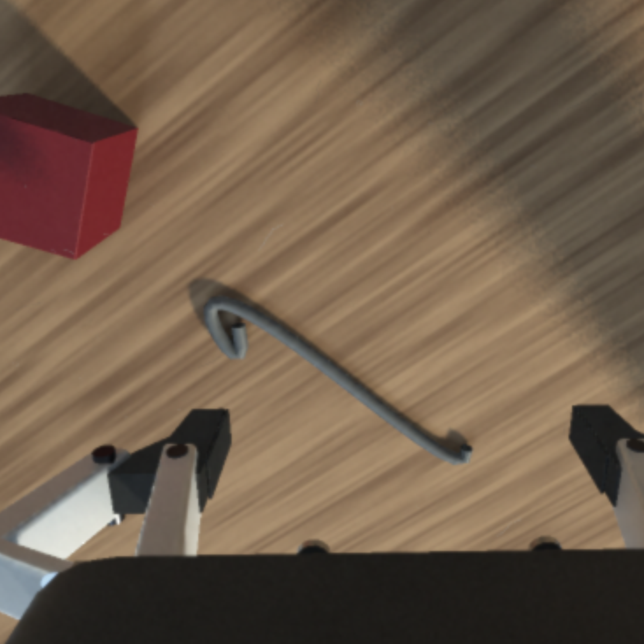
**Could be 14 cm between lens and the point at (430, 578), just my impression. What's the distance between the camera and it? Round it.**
Around 8 cm.

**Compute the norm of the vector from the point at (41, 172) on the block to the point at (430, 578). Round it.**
approx 14 cm

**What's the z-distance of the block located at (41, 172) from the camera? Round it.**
About 17 cm.

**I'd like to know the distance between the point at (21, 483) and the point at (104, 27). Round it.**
That's roughly 18 cm.

